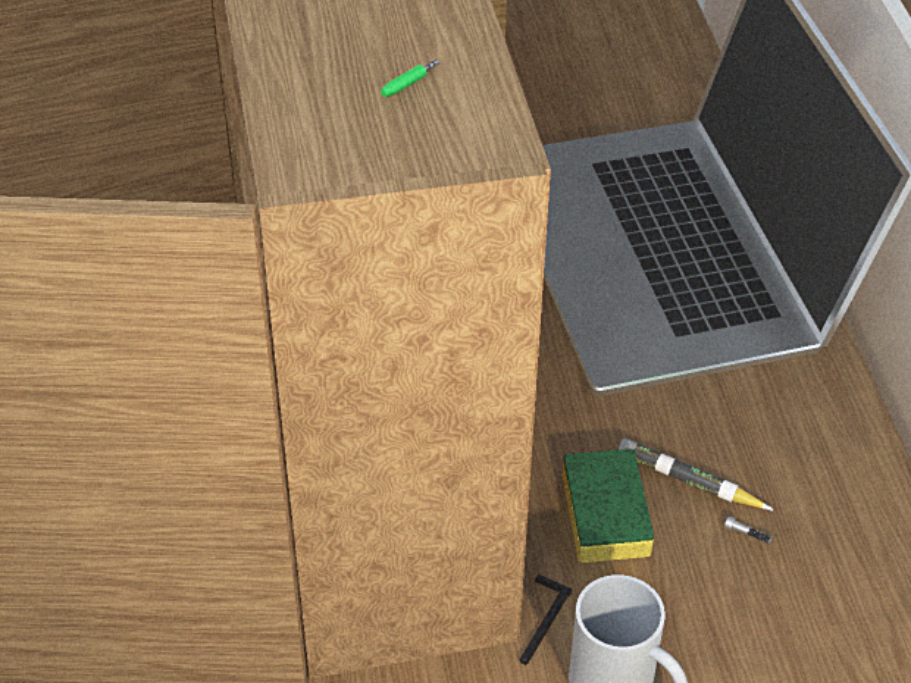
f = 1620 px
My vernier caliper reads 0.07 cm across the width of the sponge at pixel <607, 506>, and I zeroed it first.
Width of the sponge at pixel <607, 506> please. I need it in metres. I think there's been a mix-up: it looks like 0.07 metres, not 0.07 cm.
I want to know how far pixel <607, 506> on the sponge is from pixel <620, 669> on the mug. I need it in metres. about 0.19 metres
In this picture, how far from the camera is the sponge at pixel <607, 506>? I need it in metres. about 1.41 metres
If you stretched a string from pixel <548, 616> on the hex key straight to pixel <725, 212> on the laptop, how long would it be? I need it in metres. about 0.54 metres
